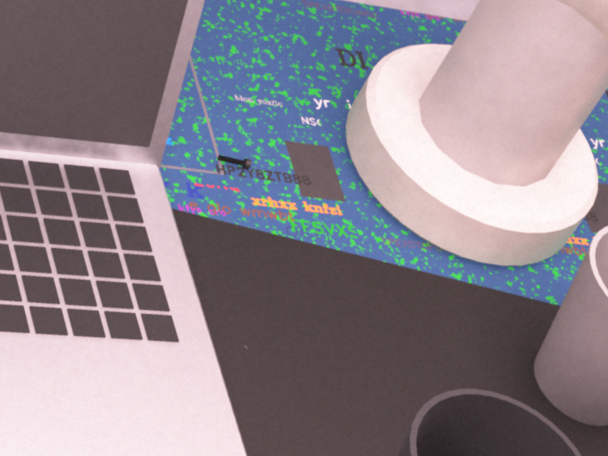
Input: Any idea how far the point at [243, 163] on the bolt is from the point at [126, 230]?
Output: 4.3 inches
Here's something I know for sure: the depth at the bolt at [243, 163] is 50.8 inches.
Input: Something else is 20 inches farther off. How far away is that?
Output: 70.8 inches
